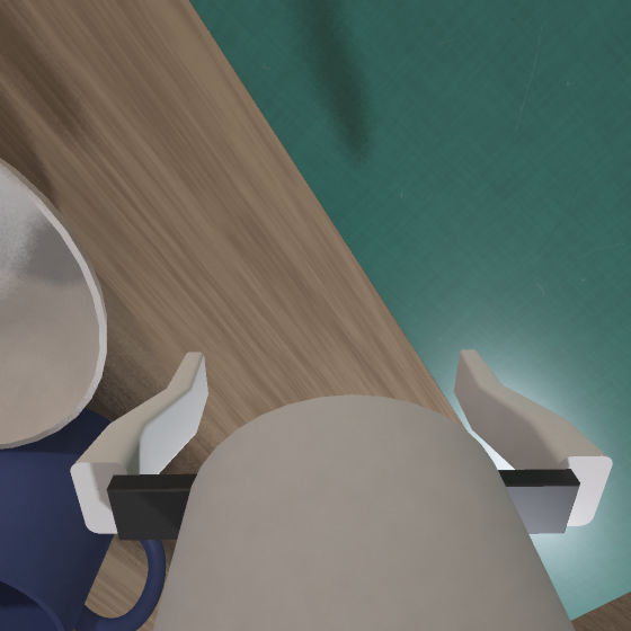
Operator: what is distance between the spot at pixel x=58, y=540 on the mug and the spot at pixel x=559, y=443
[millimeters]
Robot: 211 millimetres.
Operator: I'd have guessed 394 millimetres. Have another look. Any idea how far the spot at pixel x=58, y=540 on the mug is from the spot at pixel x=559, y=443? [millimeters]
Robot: 211 millimetres.
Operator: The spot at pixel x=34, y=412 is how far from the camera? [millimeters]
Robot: 243 millimetres.
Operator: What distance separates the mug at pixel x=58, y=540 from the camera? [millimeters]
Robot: 220 millimetres.
